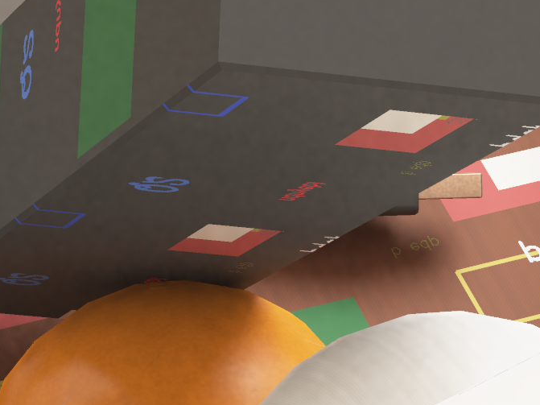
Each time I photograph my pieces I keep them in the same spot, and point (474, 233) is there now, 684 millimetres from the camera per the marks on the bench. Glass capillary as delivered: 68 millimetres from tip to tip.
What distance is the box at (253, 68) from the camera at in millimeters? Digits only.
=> 454
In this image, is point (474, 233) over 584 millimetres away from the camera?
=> Yes
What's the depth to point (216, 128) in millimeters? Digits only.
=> 486
